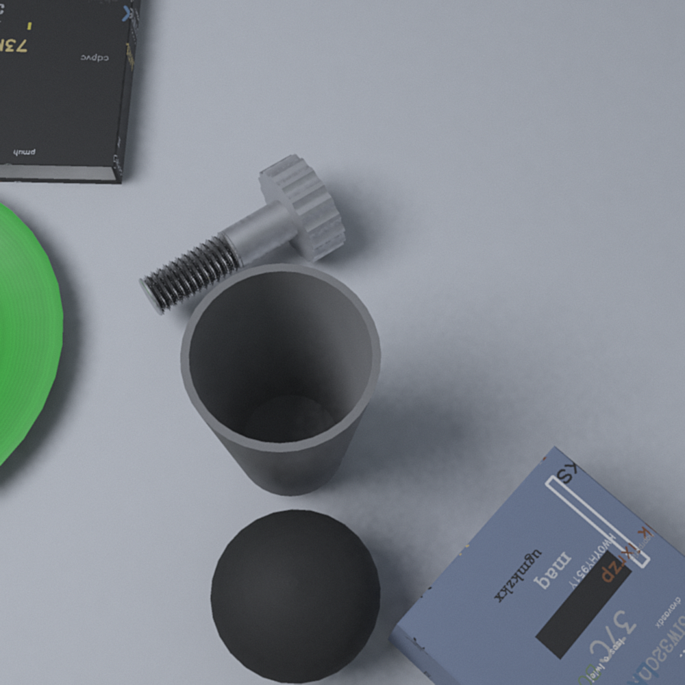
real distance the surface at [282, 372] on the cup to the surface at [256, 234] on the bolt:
2.6 inches
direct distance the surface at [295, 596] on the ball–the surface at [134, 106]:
10.8 inches
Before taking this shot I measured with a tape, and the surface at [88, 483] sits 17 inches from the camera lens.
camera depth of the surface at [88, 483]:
17 inches
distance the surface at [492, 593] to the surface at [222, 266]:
7 inches
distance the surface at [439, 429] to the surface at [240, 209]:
5.4 inches
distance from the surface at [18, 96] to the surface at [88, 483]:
7.3 inches
